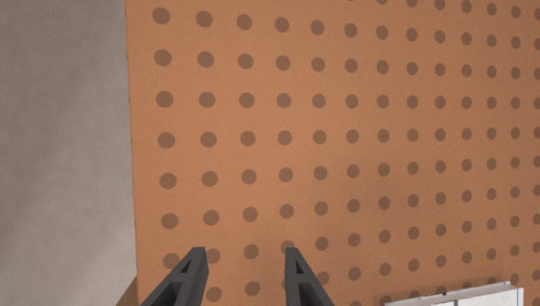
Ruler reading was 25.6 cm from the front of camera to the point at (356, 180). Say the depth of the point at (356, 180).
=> 25.6 cm
